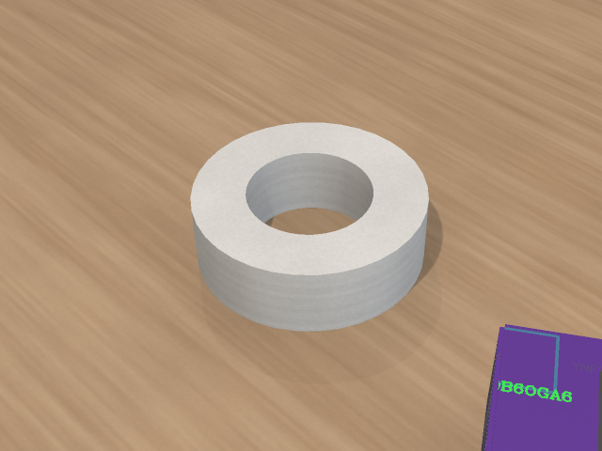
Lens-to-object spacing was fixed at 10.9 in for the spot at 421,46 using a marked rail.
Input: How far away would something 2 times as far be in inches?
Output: 21.8 in
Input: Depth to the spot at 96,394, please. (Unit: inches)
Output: approximately 7.3 in
